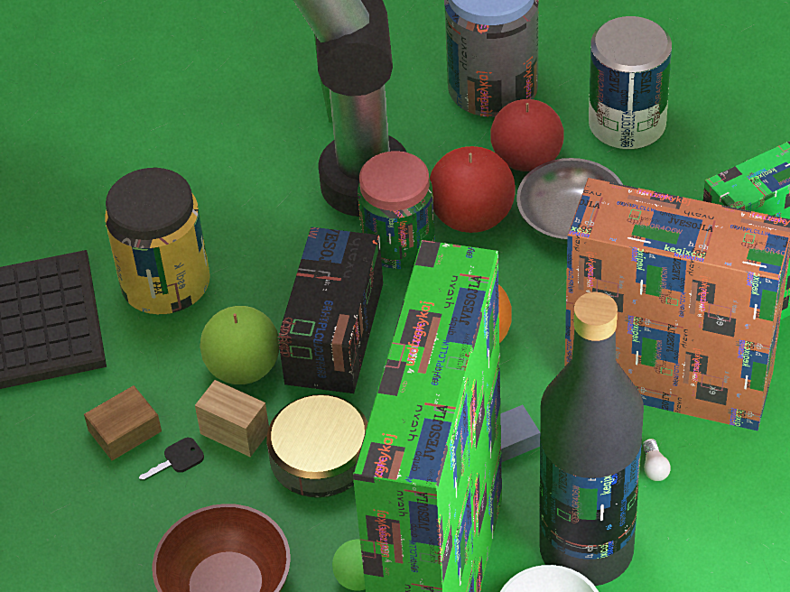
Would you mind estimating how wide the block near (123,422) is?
0.05 m
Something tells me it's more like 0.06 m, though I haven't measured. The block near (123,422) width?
0.05 m
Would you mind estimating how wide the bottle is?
0.07 m
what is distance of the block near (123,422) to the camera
1.72 m
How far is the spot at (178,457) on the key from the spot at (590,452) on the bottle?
0.4 m
